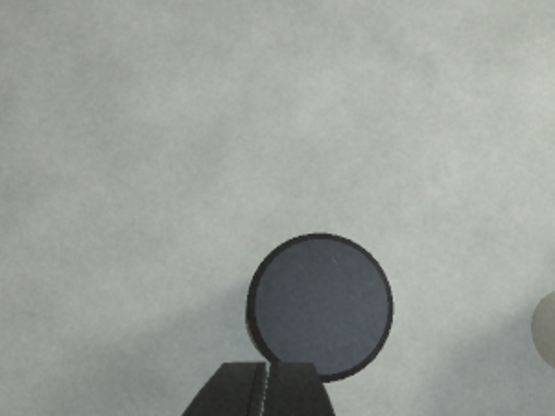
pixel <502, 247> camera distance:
15.1 inches.
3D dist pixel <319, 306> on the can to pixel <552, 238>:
9.2 inches.
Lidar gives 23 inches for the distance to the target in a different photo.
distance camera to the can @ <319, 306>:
10 inches.
